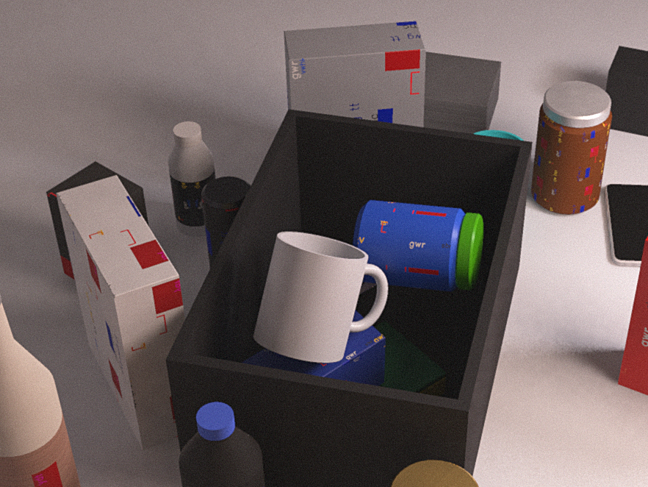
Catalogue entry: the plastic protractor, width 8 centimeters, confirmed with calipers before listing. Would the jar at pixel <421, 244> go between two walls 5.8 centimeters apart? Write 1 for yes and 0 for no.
0
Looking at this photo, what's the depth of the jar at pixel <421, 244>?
~116.1 centimeters
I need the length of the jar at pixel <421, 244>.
~12 centimeters
